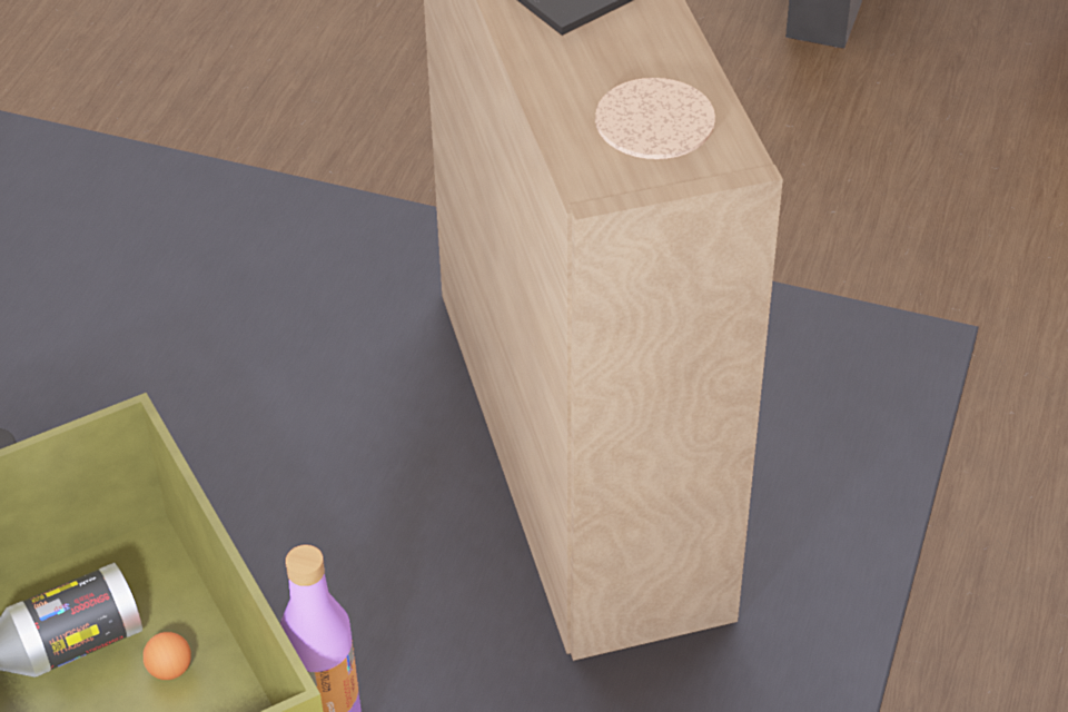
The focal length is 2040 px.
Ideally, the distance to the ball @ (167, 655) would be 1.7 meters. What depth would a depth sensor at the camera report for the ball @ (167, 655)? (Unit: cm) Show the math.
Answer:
Real size: about 4.1 cm
Edges: (144, 655), (190, 655)
Size in the image = 190 - 144 = 46 px
Depth = focal length * real size / size in the image = 2040 * 4.1 / 46 = 181.8 cm
